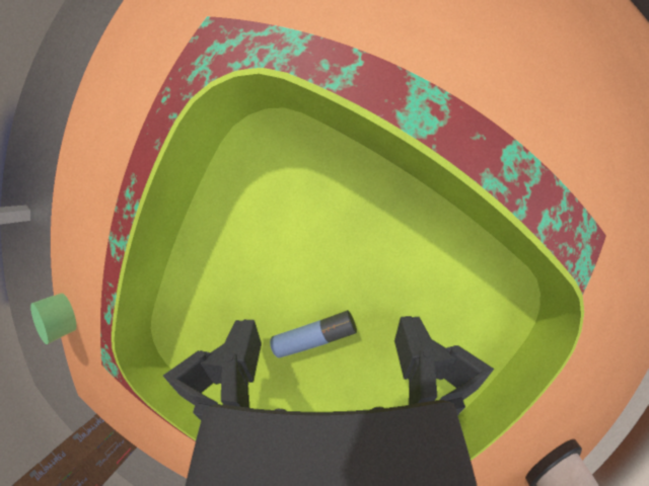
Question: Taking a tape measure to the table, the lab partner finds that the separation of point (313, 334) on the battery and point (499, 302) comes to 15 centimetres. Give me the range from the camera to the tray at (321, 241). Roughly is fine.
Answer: It's 18 centimetres away.

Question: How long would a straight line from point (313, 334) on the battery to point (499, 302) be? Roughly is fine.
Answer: 15 centimetres

